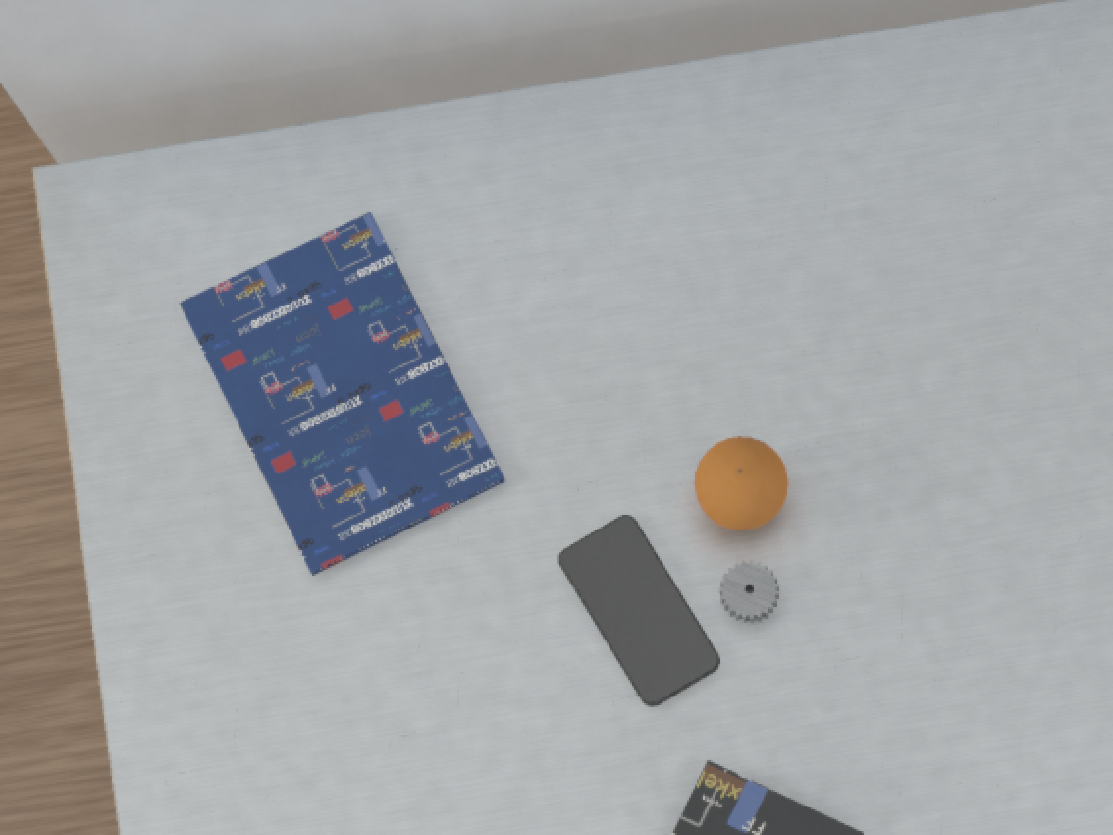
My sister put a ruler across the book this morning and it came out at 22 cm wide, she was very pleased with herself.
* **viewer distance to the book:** 308 cm
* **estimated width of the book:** 22 cm
